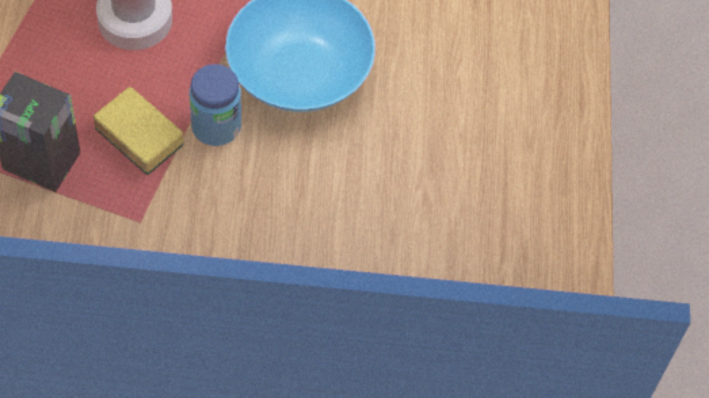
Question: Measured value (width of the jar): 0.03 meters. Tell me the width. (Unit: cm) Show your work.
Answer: True size = 3.0 cm (your figure)
There's nothing to calculate: the width is 3.0 cm.
